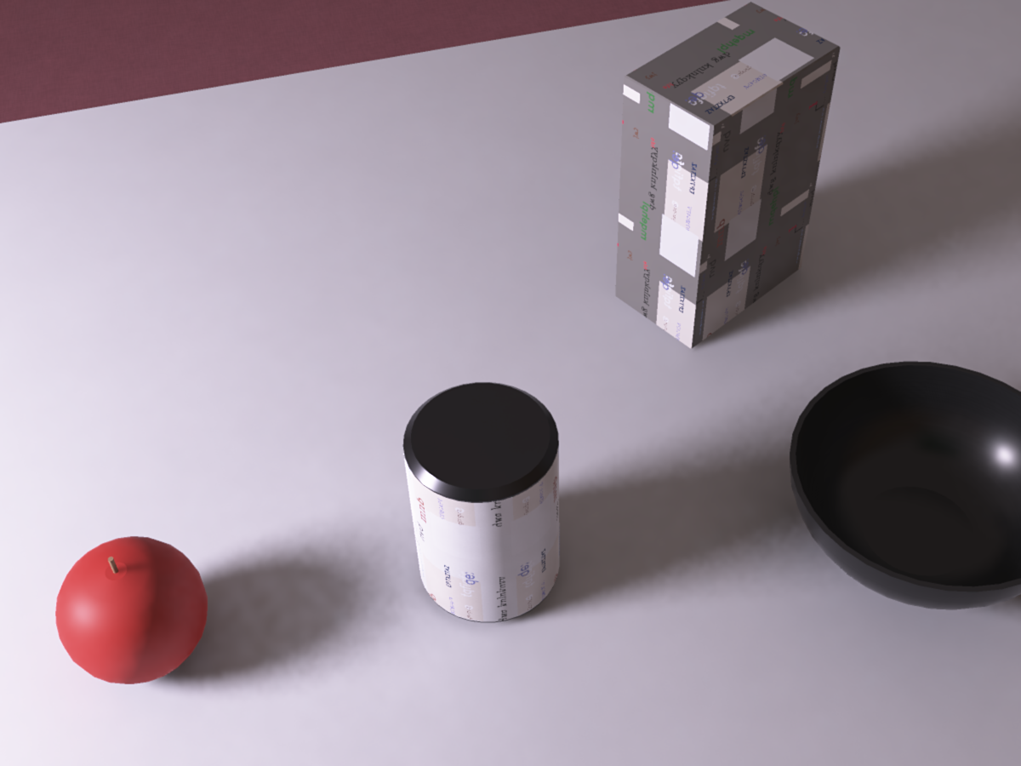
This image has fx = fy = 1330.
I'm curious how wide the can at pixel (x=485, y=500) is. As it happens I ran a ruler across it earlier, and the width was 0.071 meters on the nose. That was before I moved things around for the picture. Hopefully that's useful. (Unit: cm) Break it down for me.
True span ≈ 7.1 cm (as stated)
Answer: 7.1 cm
